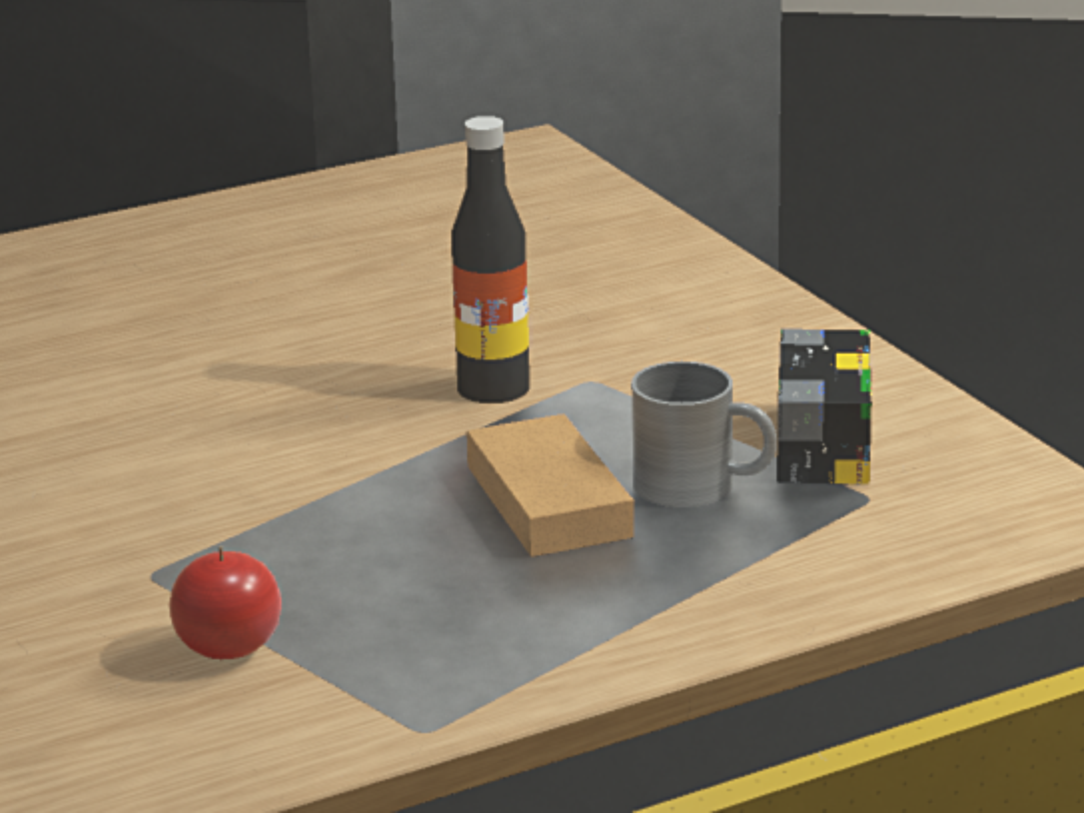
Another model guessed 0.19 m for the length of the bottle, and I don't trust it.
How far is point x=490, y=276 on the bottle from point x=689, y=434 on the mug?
0.24 m
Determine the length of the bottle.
0.24 m
